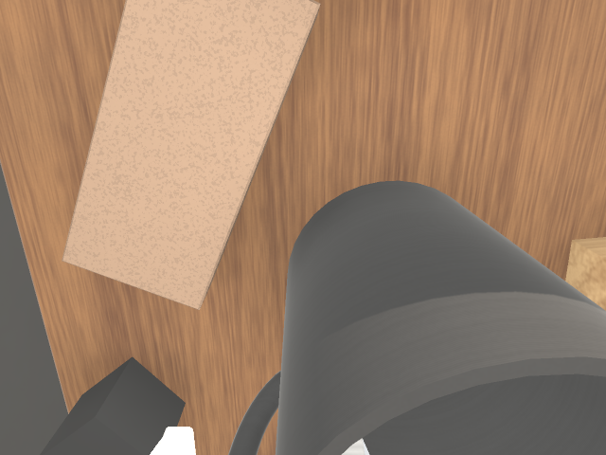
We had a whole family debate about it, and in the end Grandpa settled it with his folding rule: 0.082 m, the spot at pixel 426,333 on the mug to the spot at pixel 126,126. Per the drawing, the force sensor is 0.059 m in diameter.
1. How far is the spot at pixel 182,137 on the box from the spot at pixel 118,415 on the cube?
0.086 m
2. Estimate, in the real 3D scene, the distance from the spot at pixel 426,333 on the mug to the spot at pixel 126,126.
0.082 m
